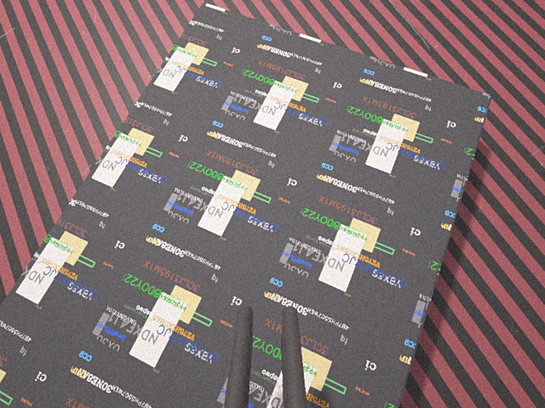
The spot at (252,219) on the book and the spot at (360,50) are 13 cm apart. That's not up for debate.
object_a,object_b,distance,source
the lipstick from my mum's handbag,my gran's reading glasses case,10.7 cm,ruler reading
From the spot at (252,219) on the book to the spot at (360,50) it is 13 cm.
